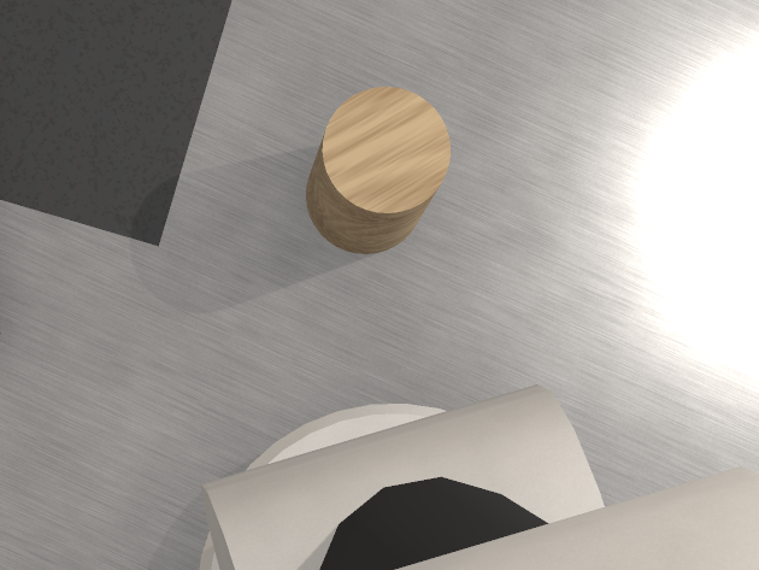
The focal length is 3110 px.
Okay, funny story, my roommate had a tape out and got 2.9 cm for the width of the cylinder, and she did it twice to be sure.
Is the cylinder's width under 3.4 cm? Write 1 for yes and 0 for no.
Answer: 1
